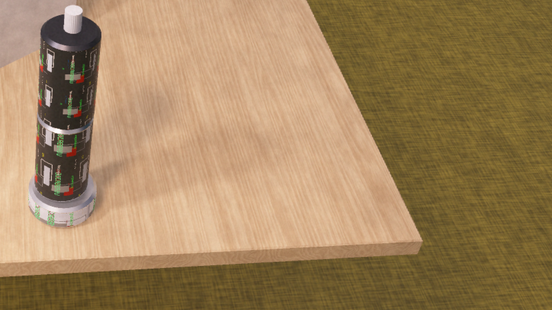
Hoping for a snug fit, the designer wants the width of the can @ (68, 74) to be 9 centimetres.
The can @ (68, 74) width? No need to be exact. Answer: 6 centimetres.
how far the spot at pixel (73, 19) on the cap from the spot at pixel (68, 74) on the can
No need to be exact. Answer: 6 centimetres.
